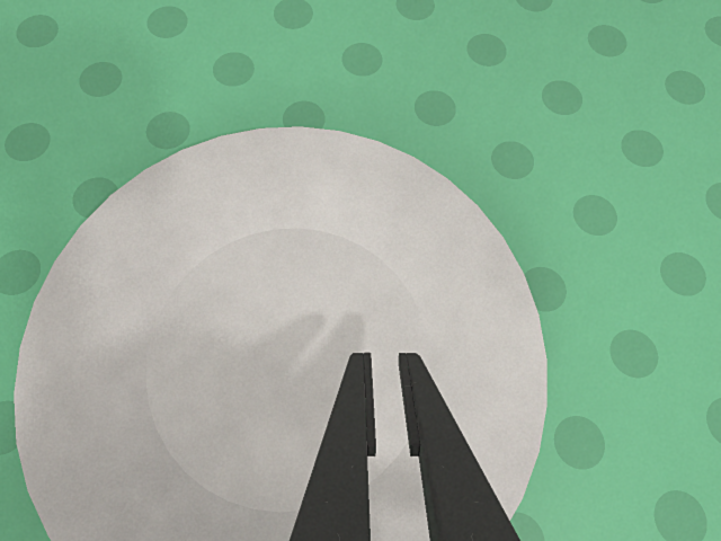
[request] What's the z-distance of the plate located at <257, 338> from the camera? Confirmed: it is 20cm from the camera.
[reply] 20cm.
